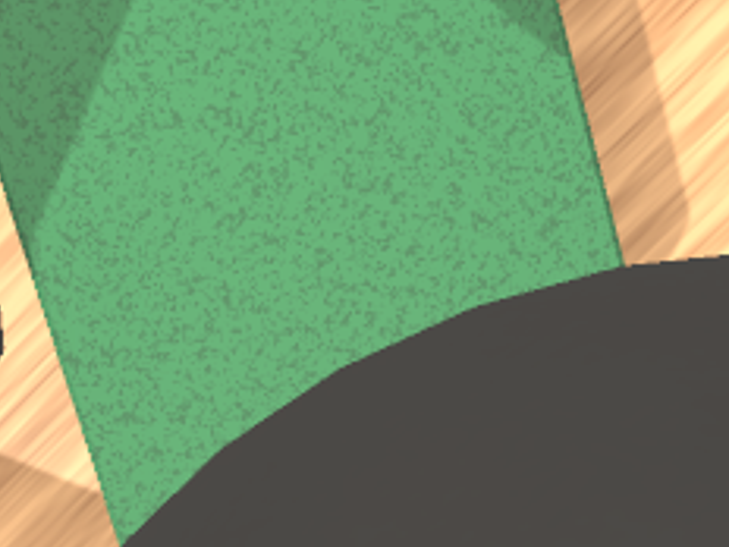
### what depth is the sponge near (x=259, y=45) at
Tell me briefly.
Roughly 132 millimeters.

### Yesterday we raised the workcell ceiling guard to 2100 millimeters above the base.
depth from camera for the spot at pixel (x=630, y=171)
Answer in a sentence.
The spot at pixel (x=630, y=171) sits about 175 millimeters away.

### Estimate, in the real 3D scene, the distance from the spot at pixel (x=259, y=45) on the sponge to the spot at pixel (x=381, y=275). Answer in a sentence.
The distance is about 33 millimeters.

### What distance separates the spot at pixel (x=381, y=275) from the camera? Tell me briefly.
Looks like 139 millimeters.

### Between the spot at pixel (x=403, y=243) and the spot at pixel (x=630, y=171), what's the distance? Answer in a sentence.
It's about 52 millimeters.

